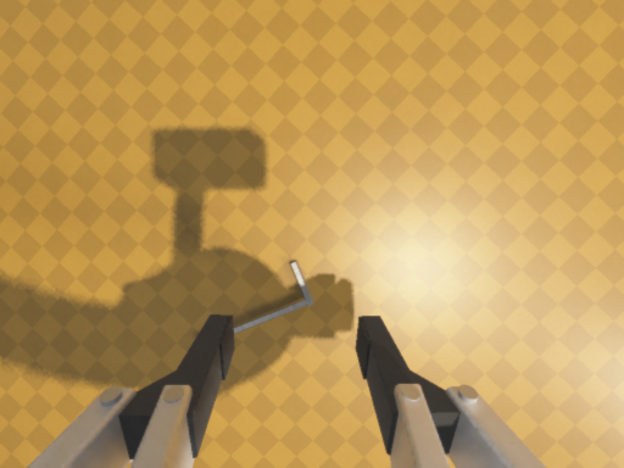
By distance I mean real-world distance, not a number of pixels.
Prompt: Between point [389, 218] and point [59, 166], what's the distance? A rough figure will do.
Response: 18 centimeters.

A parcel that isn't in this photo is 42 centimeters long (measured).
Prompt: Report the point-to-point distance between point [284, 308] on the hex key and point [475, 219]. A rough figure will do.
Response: 11 centimeters.

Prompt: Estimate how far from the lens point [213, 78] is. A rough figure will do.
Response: 15 centimeters.

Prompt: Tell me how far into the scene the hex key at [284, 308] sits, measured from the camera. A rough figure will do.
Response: 15 centimeters.

